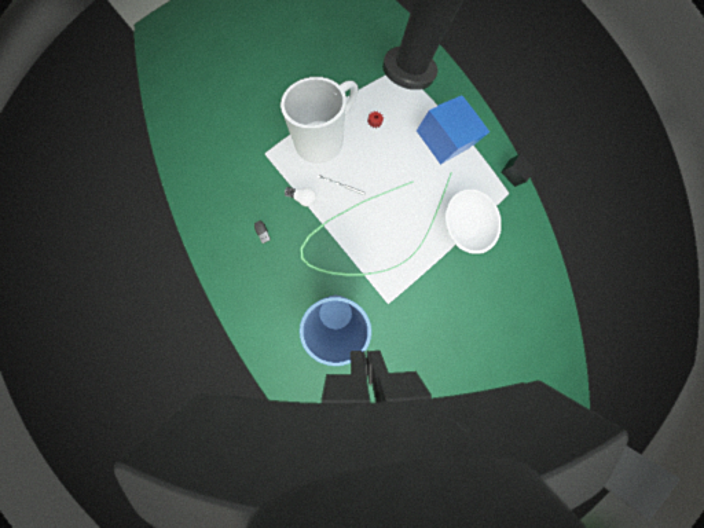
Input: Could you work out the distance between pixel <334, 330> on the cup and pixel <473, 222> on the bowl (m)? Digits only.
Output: 0.25
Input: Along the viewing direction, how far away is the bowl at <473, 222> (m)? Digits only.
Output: 0.359
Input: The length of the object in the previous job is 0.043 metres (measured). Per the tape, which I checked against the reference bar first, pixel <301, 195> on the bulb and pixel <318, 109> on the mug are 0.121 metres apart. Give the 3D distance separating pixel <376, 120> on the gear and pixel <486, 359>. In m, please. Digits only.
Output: 0.396
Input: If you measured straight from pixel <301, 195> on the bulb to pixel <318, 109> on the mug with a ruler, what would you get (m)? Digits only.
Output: 0.121
